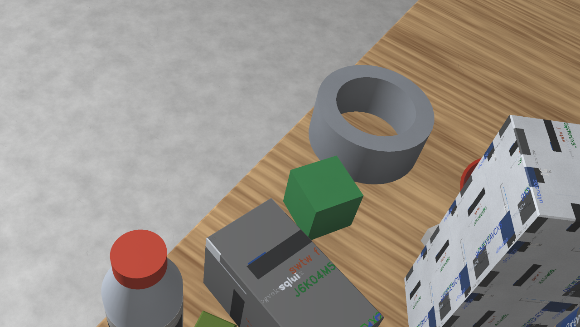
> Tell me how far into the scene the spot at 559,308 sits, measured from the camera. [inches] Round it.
about 14 inches
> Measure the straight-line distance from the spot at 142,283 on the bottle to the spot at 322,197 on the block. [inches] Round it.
about 7 inches
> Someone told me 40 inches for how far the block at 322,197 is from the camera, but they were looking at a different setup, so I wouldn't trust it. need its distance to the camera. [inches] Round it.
about 18 inches
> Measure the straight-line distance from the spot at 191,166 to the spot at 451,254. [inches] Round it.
about 48 inches
